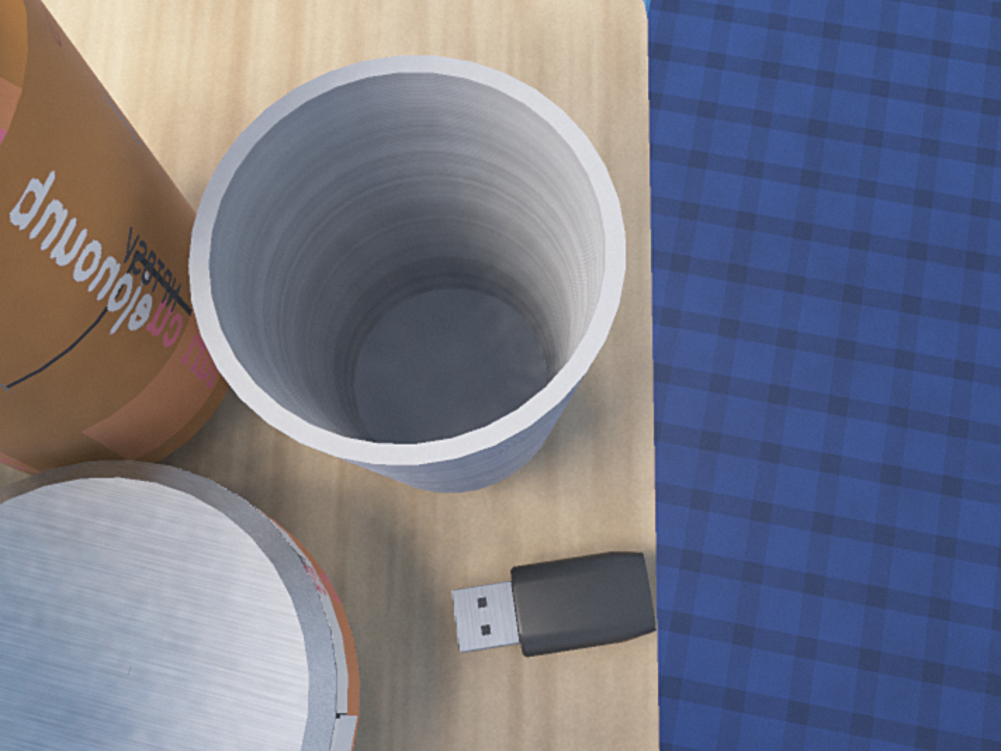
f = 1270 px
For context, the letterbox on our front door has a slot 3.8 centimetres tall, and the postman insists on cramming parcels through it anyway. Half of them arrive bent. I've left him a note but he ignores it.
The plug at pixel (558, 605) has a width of 1.7 centimetres.
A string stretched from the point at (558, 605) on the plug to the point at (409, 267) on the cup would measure 7.4 centimetres.
